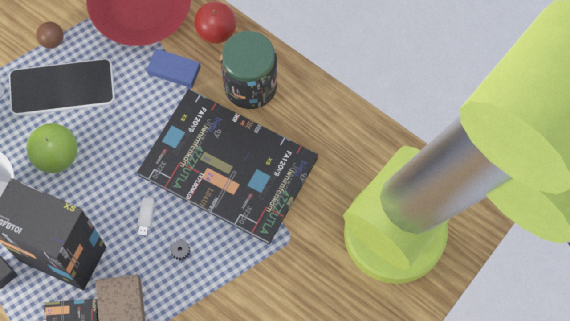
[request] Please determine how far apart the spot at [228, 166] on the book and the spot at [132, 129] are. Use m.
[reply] 0.15
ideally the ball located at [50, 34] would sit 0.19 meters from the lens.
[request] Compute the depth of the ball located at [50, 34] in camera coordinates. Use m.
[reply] 1.54
